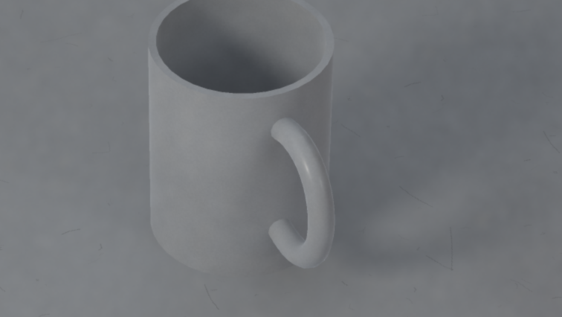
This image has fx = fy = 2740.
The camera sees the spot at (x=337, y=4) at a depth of 119.9 centimeters.
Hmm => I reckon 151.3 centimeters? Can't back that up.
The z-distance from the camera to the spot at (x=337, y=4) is 119.9 centimeters.
